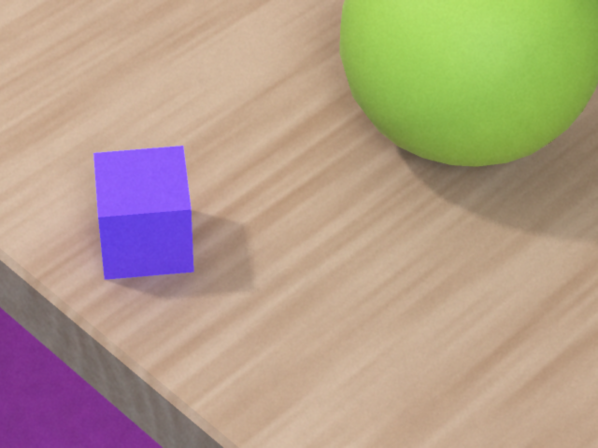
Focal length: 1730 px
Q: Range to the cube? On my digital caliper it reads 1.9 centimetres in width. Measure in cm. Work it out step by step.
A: True size = 1.9 cm (from the question)
Endpoints: (98, 216), (191, 208)
Apparent size = √((191 - 98)² + (216 - 208)²) = 93 px
Distance = focal length · true size / apparent size = 1730 · 1.9 / 93 = 35.3 cm
